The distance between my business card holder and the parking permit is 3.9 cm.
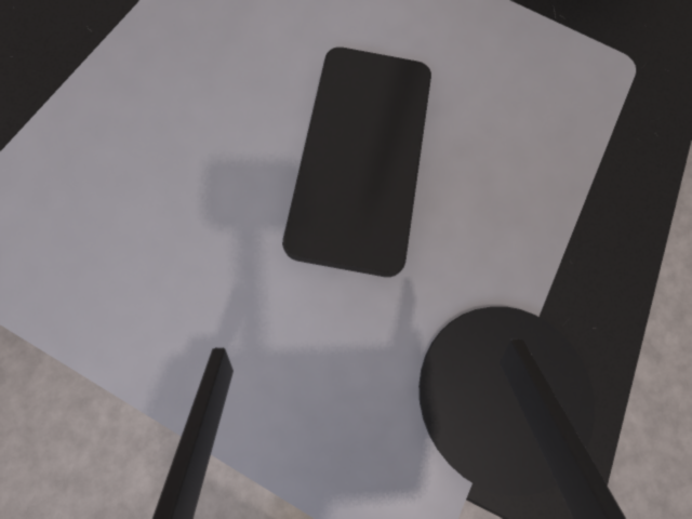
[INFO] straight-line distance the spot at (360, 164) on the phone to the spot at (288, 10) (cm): 14
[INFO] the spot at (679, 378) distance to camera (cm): 113
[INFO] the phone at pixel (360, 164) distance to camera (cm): 21
